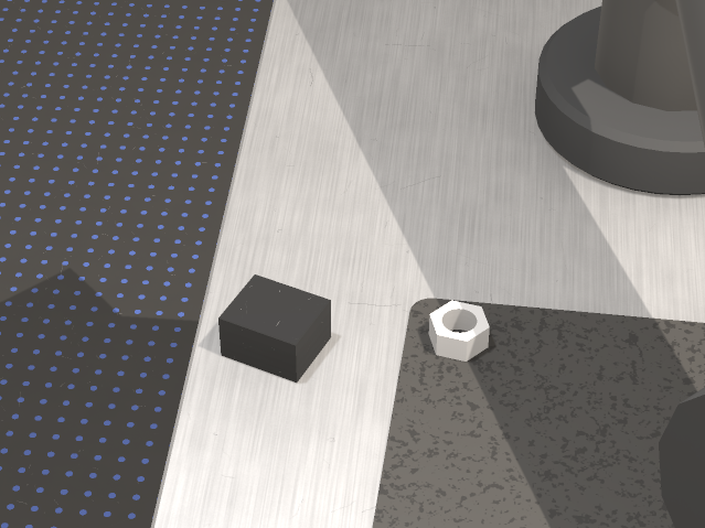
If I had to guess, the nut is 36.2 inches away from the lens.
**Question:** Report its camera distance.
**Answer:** 32.3 inches.

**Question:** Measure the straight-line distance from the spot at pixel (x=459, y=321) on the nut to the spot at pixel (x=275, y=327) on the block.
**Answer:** 3.7 inches.

